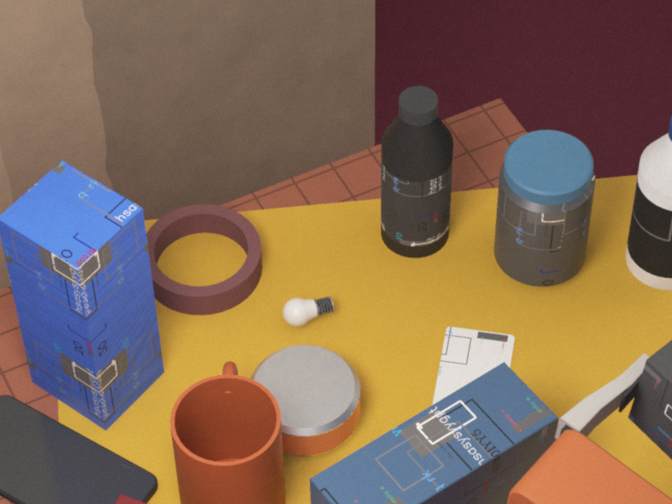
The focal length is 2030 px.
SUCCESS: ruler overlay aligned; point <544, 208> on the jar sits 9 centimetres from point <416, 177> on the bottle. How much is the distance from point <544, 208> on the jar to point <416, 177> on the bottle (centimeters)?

9 centimetres.

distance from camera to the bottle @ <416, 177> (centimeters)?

Roughly 139 centimetres.

